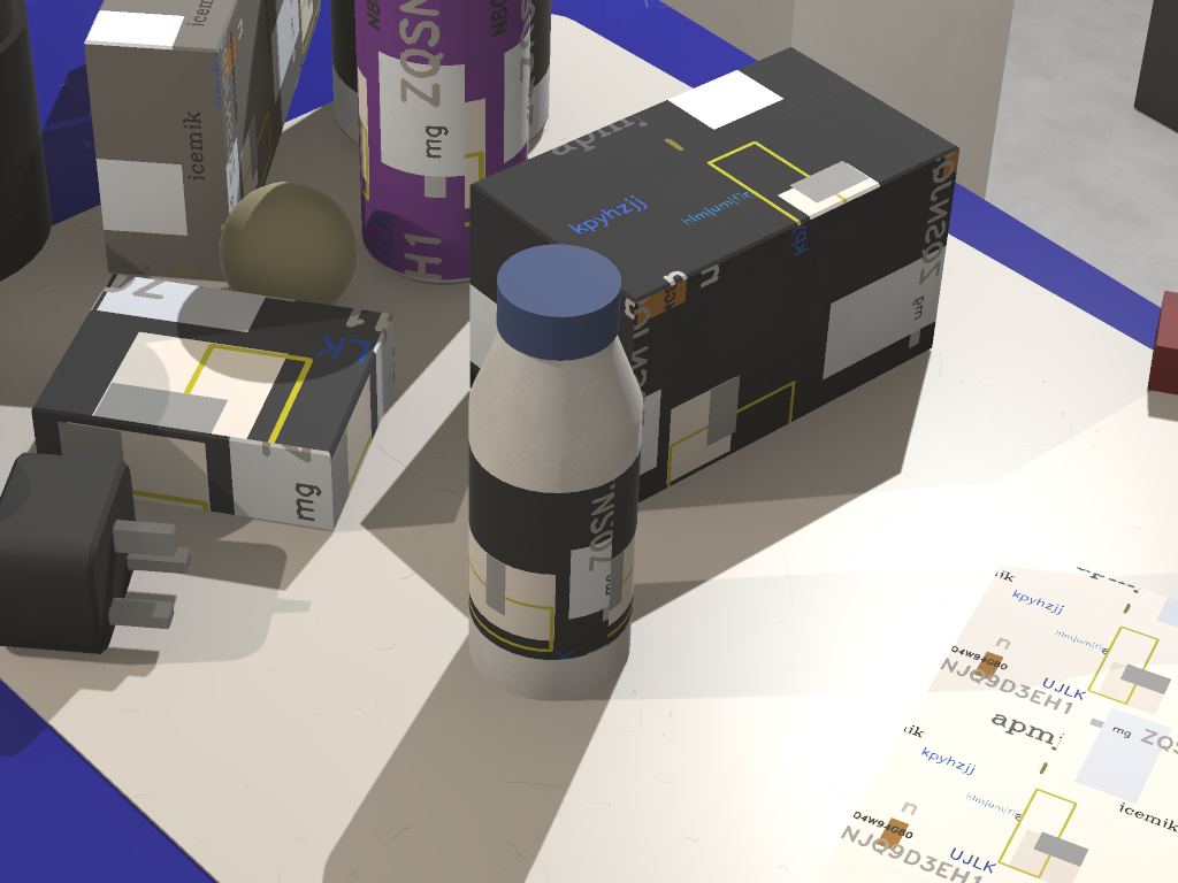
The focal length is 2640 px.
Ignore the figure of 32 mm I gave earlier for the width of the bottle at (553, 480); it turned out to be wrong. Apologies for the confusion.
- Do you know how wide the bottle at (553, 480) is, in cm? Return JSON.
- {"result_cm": 4.3}
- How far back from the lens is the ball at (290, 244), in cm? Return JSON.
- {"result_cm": 79}
